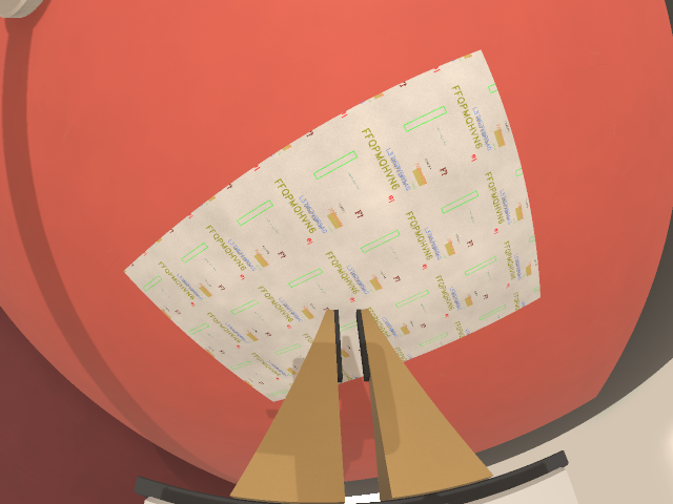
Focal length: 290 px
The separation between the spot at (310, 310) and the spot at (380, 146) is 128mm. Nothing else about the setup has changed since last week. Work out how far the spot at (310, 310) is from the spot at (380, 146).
128mm

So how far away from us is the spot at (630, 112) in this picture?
123mm

